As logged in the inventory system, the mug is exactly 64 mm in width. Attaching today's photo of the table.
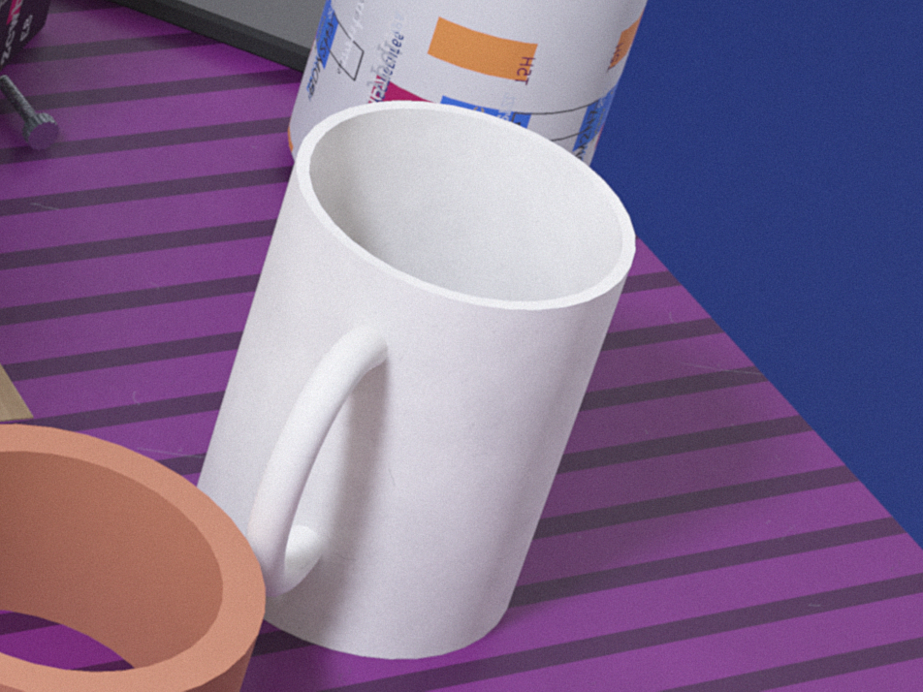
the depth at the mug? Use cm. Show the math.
True size ≈ 6.4 cm (given)
Endpoints: (245, 327), (569, 435)
Size in pixels = √((569 − 245)² + (435 − 327)²) = 342 px
Focal length ≈ 4440 px
Depth = focal length × true size ÷ size in pixels = 4440 × 6.4 ÷ 342 = 83.1 cm
